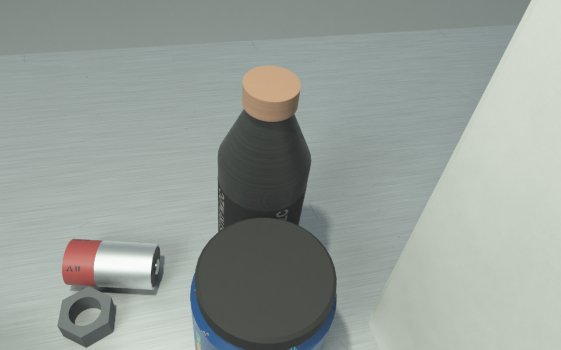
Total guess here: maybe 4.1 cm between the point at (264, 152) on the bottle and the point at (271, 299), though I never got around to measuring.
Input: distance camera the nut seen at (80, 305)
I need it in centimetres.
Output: 33.6 cm.
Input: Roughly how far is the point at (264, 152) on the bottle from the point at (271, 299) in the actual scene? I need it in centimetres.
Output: 7.6 cm.
